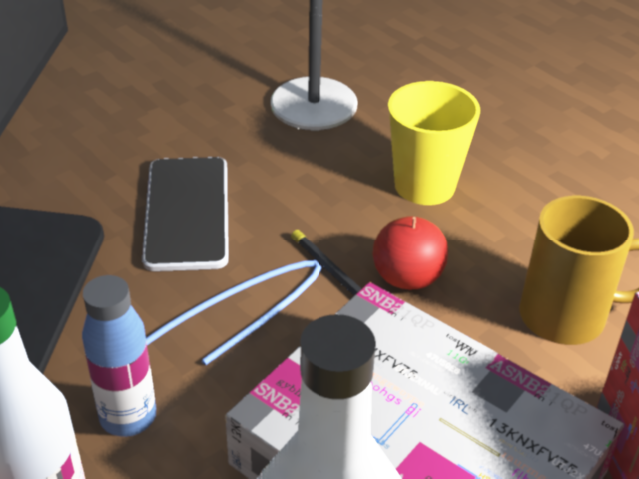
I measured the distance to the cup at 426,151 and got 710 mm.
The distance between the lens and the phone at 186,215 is 728 mm.
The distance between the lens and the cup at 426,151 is 710 mm.
